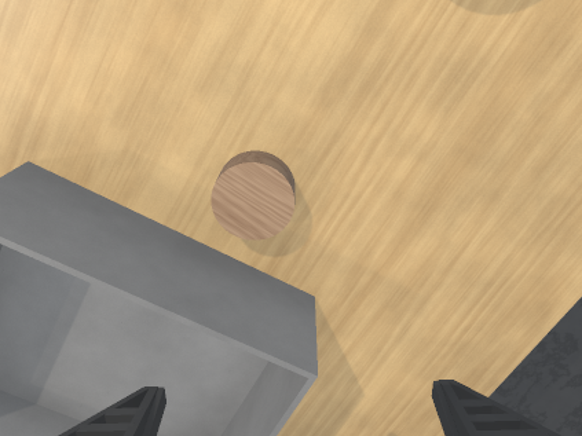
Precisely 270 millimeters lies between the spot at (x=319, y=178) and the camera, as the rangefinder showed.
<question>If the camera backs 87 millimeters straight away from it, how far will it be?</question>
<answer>357 millimeters</answer>
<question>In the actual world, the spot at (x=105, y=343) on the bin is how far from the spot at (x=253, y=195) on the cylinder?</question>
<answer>140 millimeters</answer>
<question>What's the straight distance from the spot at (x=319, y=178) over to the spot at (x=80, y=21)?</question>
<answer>138 millimeters</answer>
